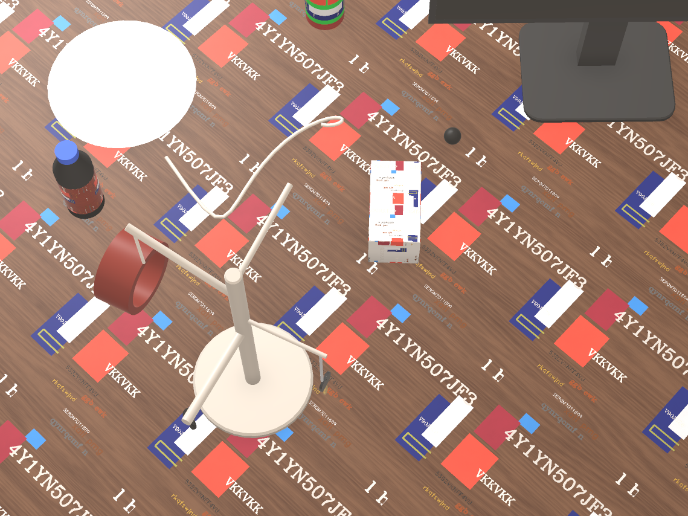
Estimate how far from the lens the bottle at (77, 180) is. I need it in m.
about 1.89 m
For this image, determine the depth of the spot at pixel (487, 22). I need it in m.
about 1.96 m
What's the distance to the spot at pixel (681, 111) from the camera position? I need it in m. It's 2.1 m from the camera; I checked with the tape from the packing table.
2.1 m
